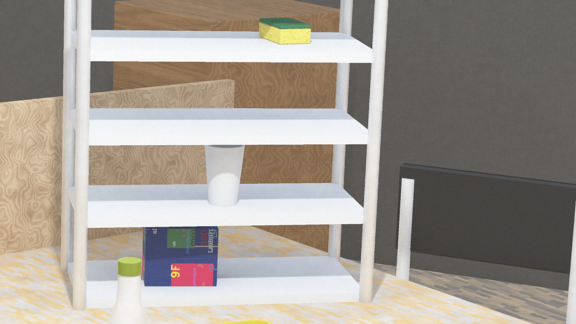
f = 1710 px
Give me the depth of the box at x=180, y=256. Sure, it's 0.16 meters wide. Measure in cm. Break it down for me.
Real span = 16.0 cm (given)
Edge pixels: (142, 256), (217, 256)
Apparent span = 217 - 142 = 75 px
Depth = focal length * real span / apparent span = 1710 * 16.0 / 75 = 364.8 cm
